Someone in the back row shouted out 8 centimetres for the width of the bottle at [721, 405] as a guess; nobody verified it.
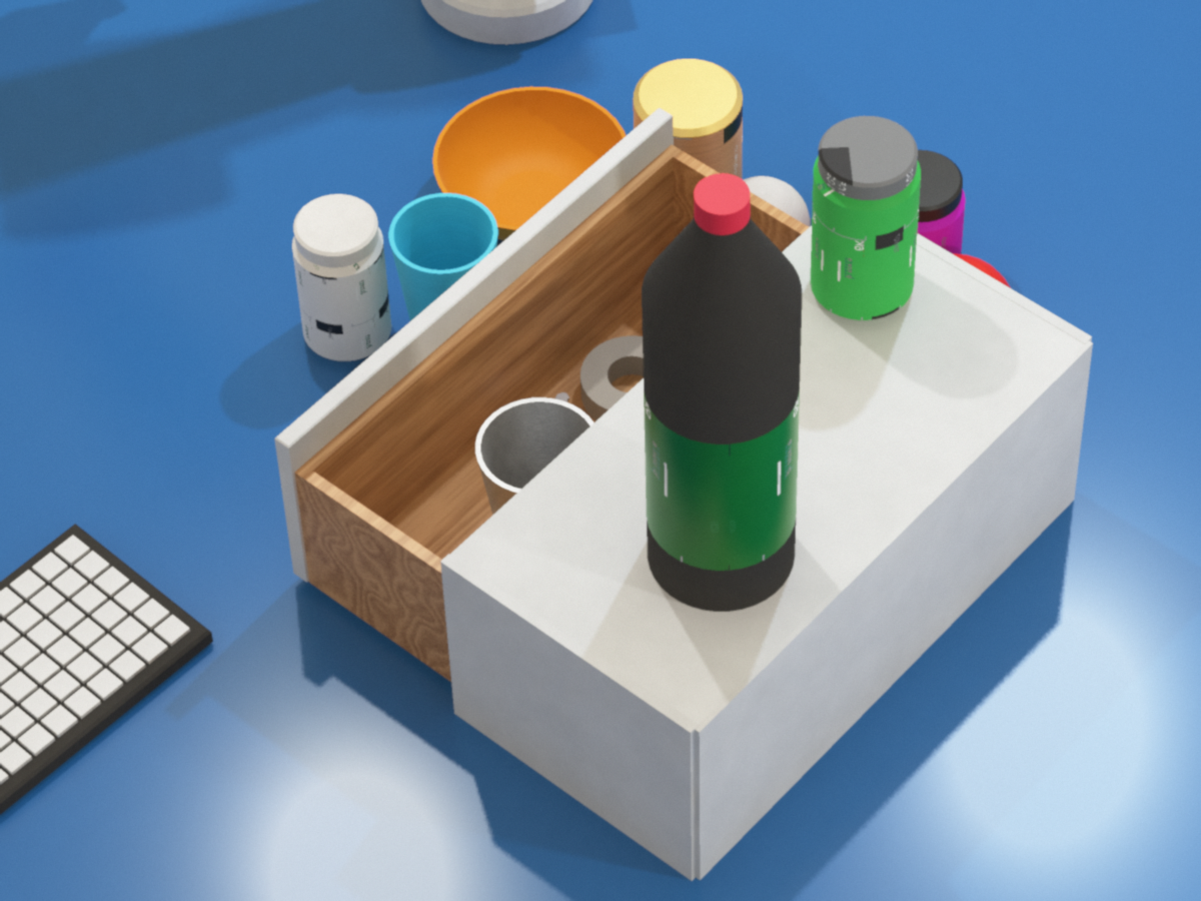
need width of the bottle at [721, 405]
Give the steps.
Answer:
Distance ≈ 209.9 cm
Edge pixels: (644, 392), (799, 392)
Apparent span = 799 − 644 = 155 px
Focal length ≈ 3780 px
Actual span = distance × apparent span / focal length = 209.9 × 155 / 3780 = 8.6 cm
